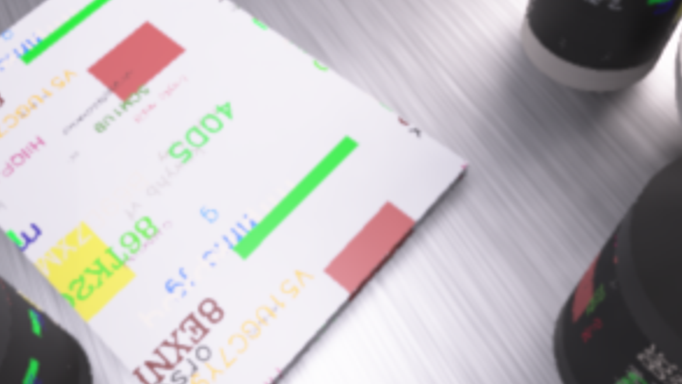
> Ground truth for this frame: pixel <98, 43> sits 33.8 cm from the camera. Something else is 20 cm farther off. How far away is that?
53.8 cm
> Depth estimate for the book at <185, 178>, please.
30.2 cm
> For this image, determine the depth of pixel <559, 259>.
29.2 cm
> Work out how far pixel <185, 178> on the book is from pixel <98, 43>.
9.2 cm
